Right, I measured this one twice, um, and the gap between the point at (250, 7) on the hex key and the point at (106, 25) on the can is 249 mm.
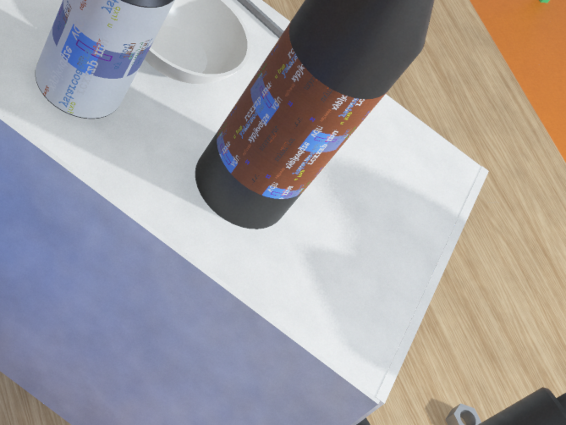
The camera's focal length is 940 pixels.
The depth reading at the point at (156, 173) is 673 mm.
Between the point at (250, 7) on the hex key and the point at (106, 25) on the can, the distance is 249 mm.
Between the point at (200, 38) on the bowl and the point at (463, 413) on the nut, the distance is 540 mm.
